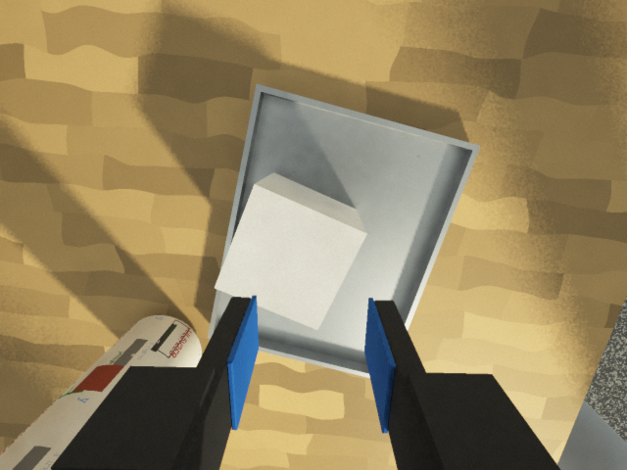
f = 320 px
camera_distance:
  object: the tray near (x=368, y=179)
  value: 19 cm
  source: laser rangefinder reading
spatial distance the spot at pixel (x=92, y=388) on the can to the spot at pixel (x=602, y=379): 155.5 cm
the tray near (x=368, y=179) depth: 19 cm
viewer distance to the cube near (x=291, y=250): 14.7 cm
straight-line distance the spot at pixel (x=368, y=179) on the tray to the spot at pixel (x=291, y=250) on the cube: 7.2 cm
